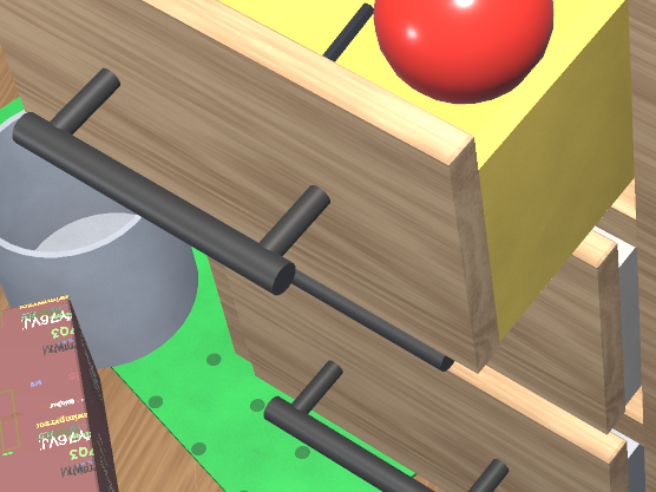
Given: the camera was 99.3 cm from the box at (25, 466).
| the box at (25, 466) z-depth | 99.3 cm |
